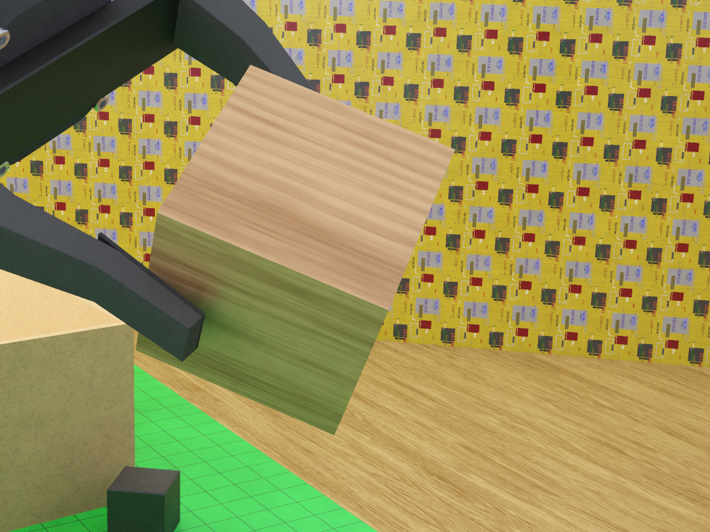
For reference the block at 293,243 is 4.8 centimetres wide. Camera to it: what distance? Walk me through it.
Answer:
True size = 4.8 cm (your figure)
Opposite edges: (168, 195), (395, 292)
Size in the image = √((395 - 168)² + (292 - 195)²) = 247 px
Focal length ≈ 1190 px
Depth = focal length × true size / size in the image = 1190 × 4.8 / 247 = 23.1 cm
